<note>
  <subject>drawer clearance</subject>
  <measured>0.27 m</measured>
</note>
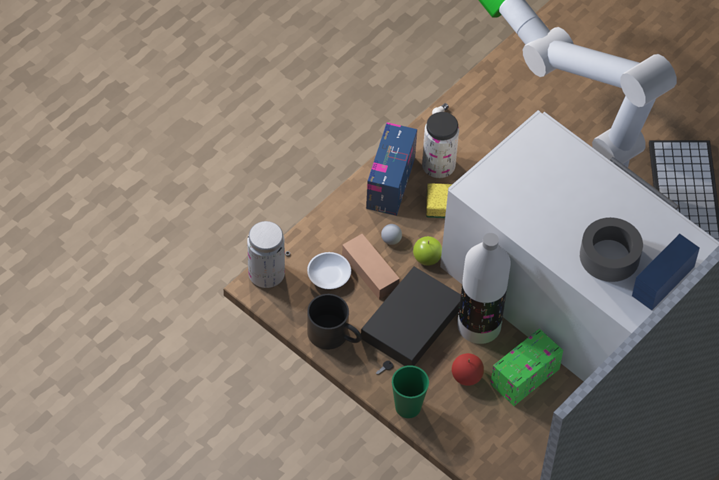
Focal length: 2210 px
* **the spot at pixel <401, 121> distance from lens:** 5.73 m.
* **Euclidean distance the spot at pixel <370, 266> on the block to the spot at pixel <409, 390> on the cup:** 0.29 m.
